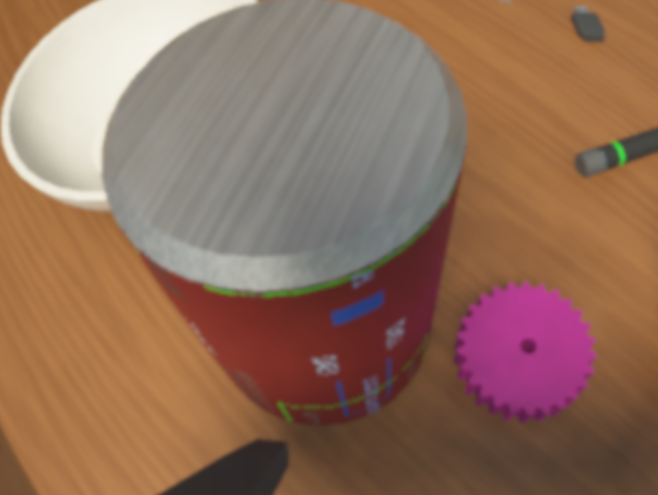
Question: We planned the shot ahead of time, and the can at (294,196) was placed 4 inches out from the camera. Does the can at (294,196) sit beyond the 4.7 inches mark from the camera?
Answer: no

